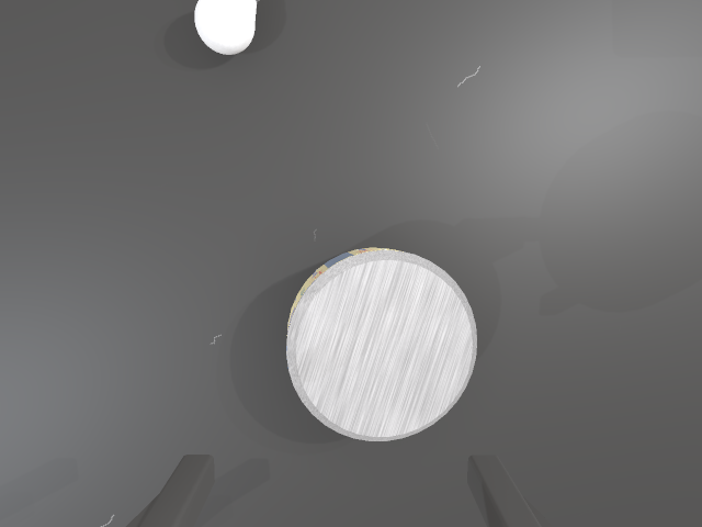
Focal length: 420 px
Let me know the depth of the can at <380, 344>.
Around 178 millimetres.
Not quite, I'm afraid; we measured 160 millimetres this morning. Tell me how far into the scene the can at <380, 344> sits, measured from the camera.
160 millimetres.
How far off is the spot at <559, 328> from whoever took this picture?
Around 204 millimetres.
